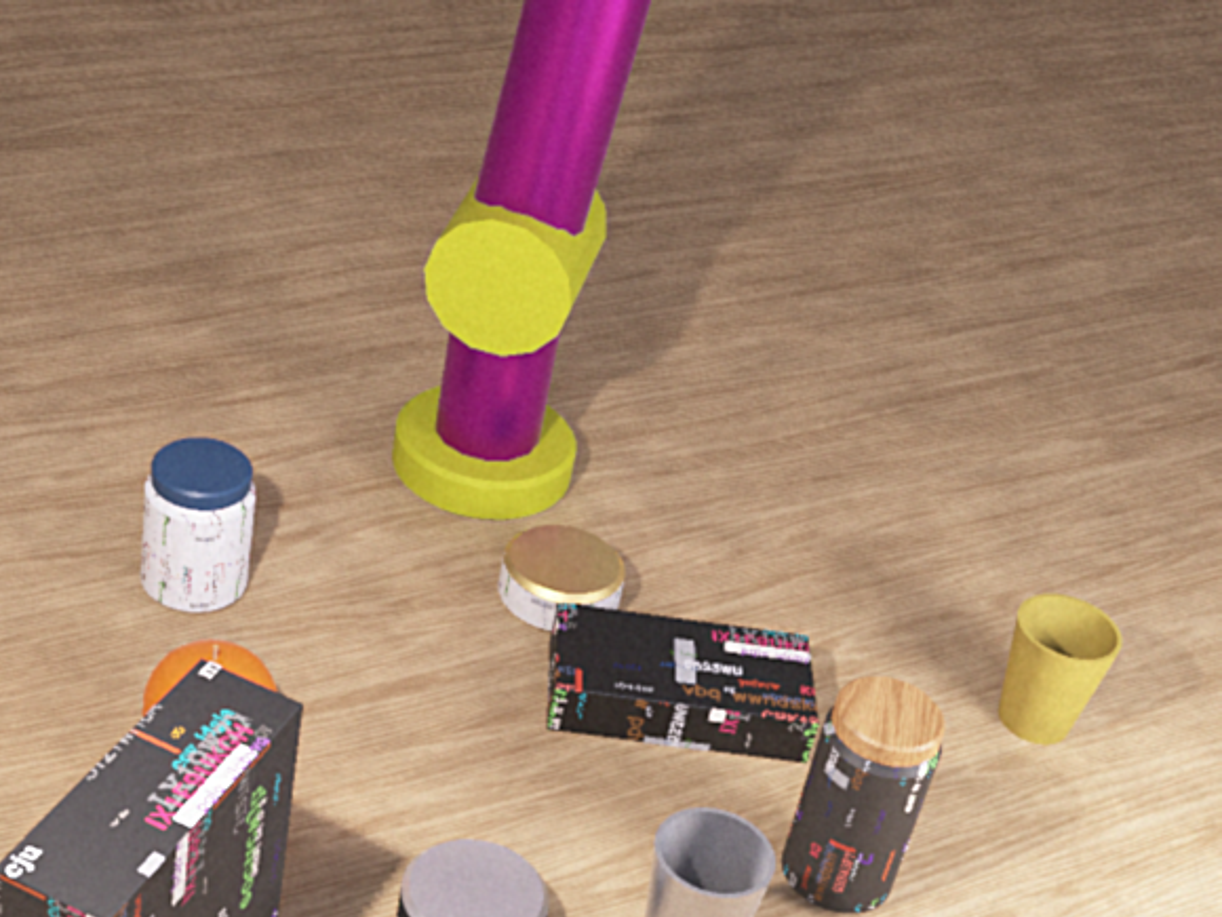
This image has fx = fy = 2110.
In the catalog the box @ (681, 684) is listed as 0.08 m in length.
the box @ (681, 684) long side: 0.08 m
